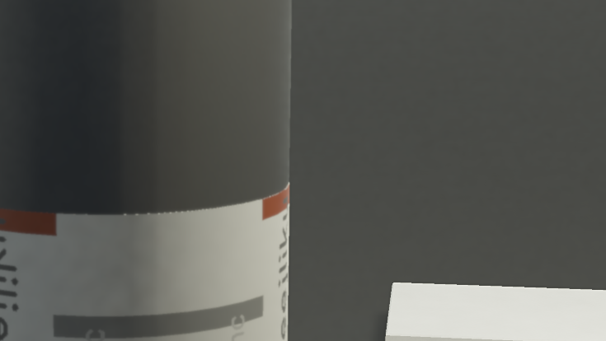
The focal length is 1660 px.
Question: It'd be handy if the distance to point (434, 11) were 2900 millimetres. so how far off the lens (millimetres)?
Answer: 3068

